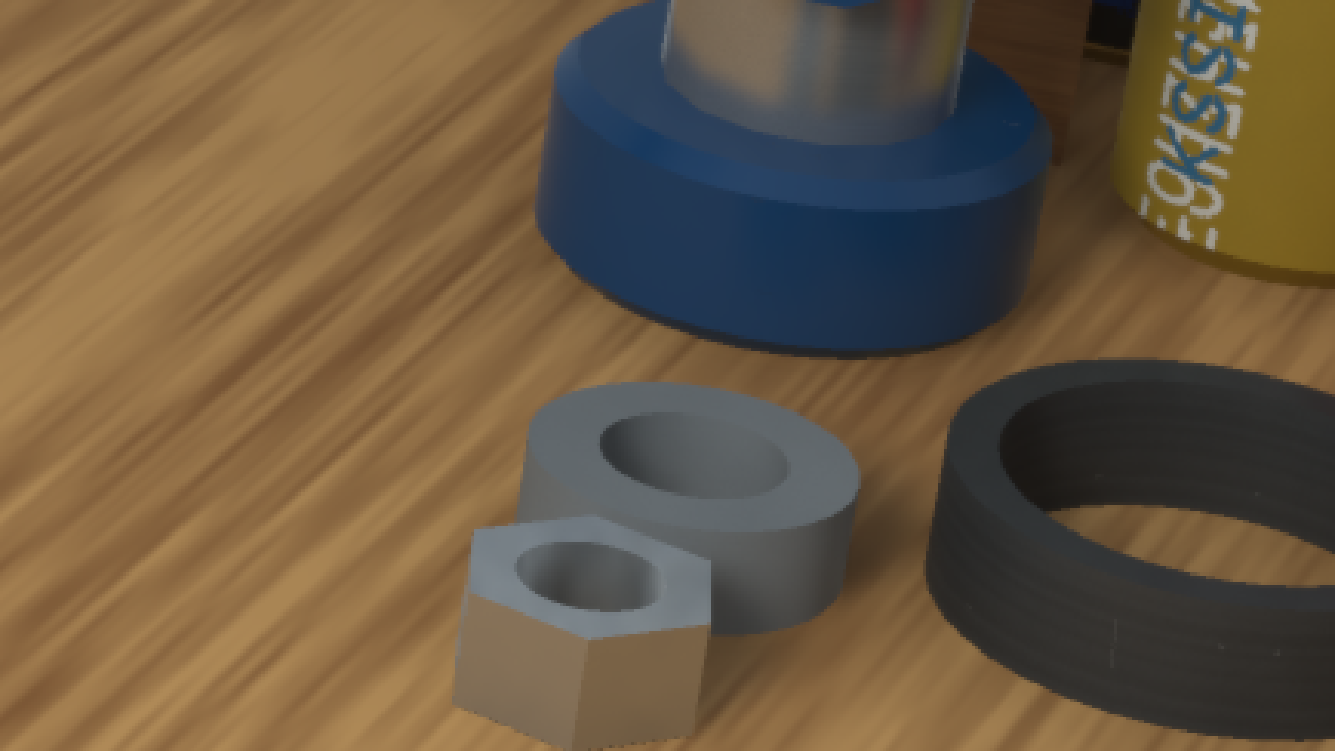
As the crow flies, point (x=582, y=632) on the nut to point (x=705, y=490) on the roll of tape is 3.6 in.
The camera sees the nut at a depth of 42.1 in.
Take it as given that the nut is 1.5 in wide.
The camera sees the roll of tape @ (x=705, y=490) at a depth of 44.7 in.
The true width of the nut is 1.5 in.
